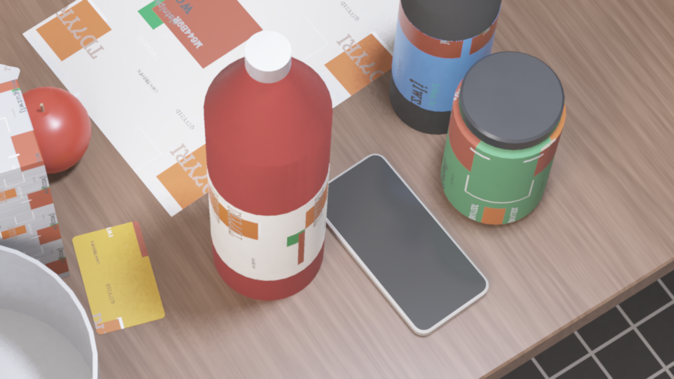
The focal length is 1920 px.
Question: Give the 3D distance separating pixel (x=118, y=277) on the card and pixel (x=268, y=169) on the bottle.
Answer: 0.26 meters

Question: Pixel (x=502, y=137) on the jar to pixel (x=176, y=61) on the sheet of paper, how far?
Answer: 0.32 meters

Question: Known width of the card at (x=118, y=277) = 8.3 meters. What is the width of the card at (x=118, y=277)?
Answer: 8.3 meters can't be right. It looks like about 0.05 meters.

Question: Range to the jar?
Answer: 1.4 meters

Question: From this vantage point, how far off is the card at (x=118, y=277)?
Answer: 1.5 meters

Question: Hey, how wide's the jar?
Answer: 0.08 meters

